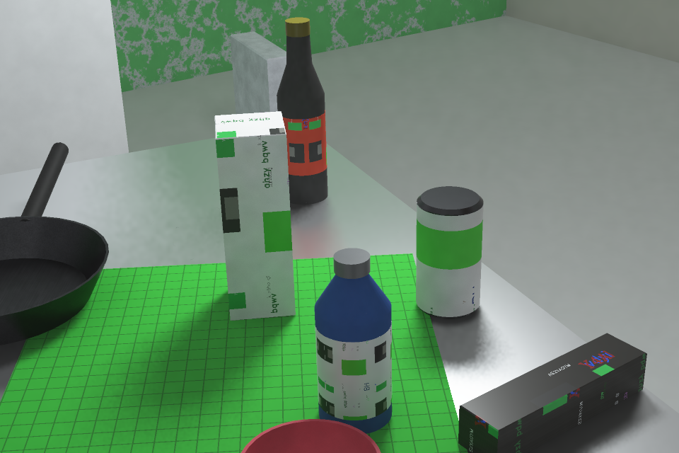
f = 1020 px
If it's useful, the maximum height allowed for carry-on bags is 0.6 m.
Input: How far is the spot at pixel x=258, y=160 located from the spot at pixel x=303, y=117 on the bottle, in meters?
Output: 0.29 m.
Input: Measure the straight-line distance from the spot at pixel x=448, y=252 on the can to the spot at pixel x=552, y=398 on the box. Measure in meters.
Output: 0.21 m.
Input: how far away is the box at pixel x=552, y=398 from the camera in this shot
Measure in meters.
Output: 0.84 m.
